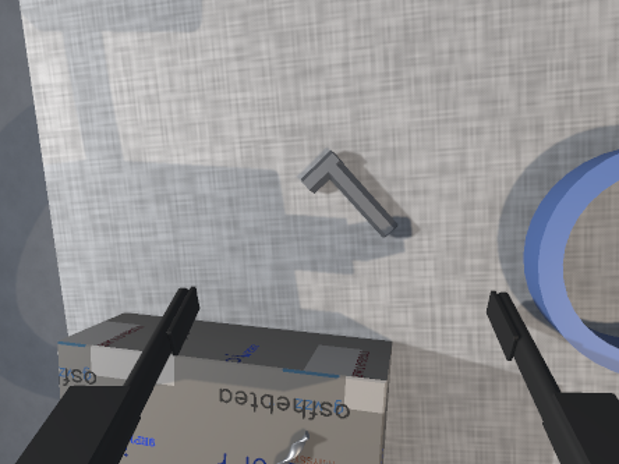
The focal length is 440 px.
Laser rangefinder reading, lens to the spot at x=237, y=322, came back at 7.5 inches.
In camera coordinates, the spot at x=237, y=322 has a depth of 7.5 inches.
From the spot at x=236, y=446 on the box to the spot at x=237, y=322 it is 2.1 inches.
